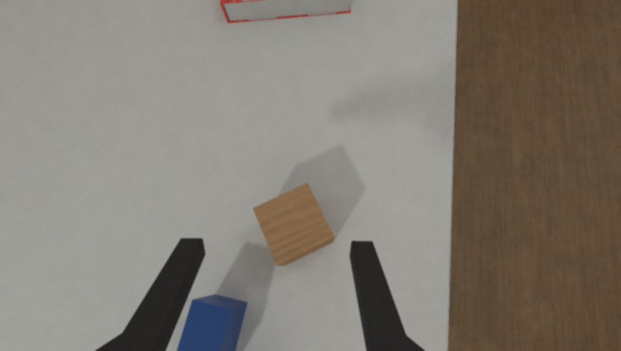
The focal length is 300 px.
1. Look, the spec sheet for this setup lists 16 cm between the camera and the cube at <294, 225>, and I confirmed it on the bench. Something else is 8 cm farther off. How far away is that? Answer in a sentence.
That comes to 24 cm.
